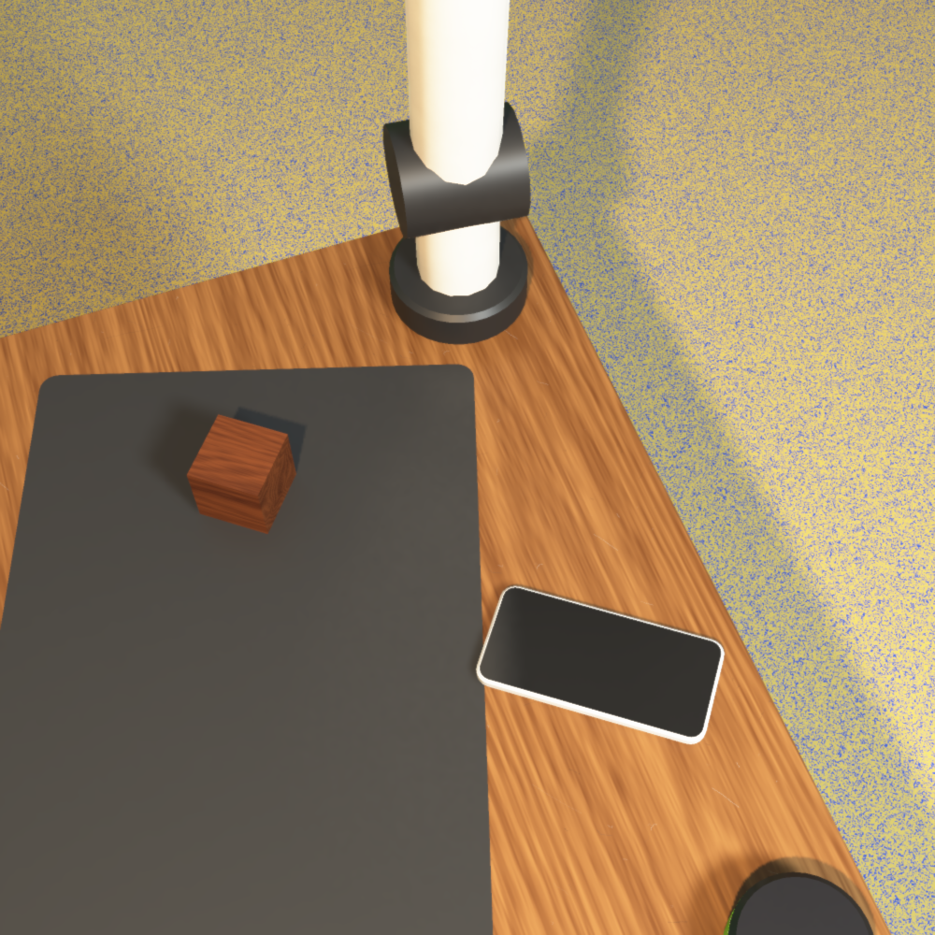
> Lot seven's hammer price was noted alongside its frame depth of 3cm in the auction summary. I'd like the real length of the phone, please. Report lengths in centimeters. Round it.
around 15cm
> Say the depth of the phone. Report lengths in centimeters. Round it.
I'd estimate 94cm.
